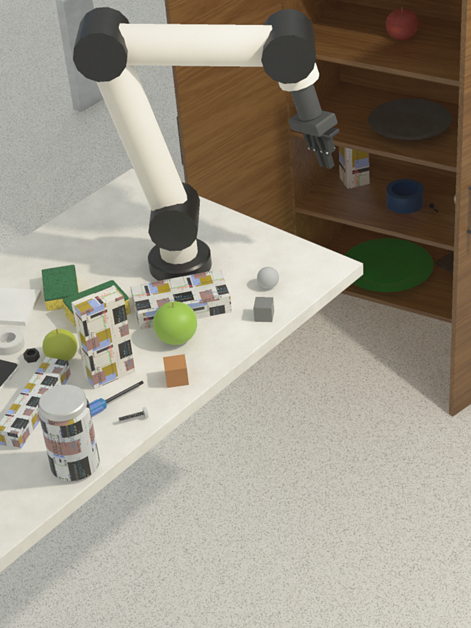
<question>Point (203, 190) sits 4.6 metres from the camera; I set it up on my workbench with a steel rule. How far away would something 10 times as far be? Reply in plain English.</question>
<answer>That comes to 46 metres.</answer>
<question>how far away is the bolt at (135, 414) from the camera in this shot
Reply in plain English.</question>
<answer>3.09 metres.</answer>
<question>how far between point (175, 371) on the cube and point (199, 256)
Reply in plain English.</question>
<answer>I get 0.46 metres.</answer>
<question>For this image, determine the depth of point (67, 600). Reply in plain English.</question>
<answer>4.04 metres from the camera.</answer>
